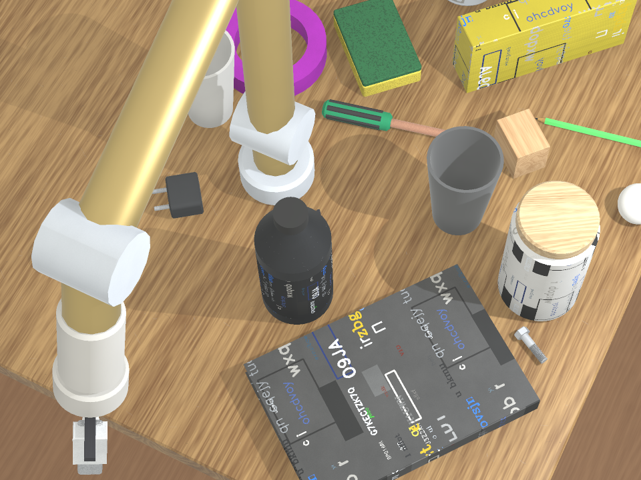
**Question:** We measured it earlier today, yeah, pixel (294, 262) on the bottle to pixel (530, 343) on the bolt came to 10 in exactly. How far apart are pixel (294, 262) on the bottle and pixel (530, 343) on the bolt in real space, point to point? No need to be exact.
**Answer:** 10 in

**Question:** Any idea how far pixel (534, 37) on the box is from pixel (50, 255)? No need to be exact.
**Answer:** 25 in

